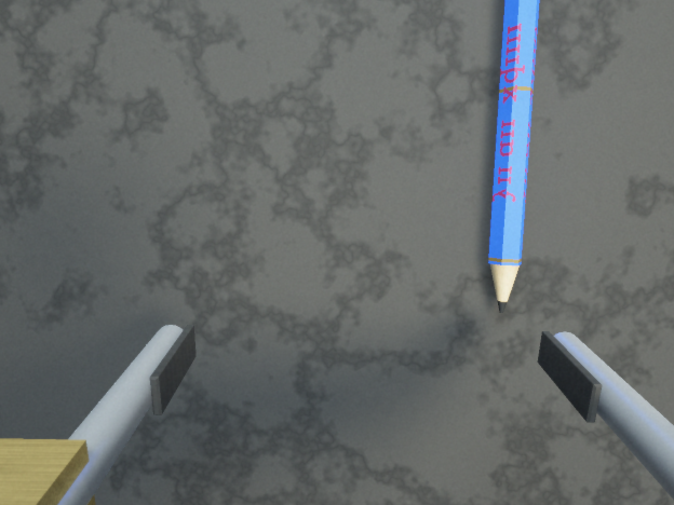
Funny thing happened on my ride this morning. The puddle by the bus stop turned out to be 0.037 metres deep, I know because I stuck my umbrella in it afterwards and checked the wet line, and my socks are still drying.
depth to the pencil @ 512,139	0.15 metres
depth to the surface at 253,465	0.17 metres
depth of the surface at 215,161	0.159 metres
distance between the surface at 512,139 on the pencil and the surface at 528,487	0.125 metres
